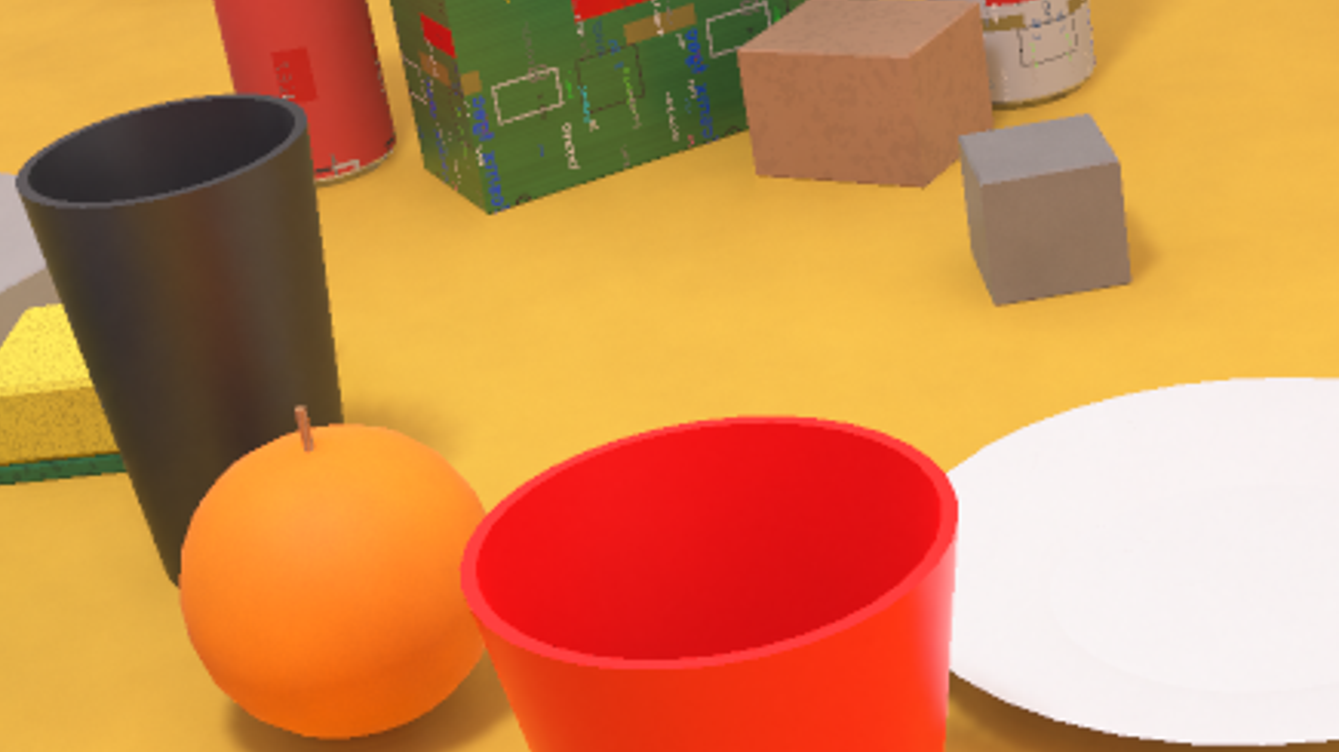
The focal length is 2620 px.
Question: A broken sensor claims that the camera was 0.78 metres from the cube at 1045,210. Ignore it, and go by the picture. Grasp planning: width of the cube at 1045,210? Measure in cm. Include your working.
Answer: Depth ≈ 72.9 cm
Endpoints: (969, 222), (1121, 197)
Span in pixels = √((1121 - 969)² + (222 - 197)²) = 154 px
Physical span = depth × span in pixels / focal length = 72.9 × 154 / 2620 = 4.3 cm
